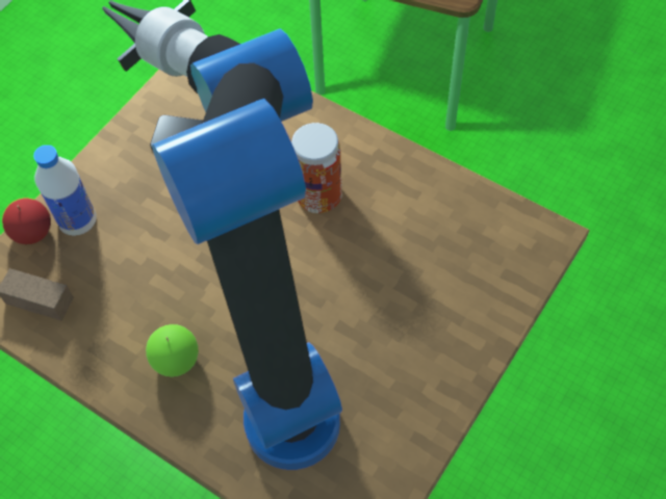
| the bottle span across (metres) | 0.06 |
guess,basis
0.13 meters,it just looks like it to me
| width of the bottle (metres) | 0.06 |
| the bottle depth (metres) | 1.33 |
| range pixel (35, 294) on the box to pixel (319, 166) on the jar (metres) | 0.44 |
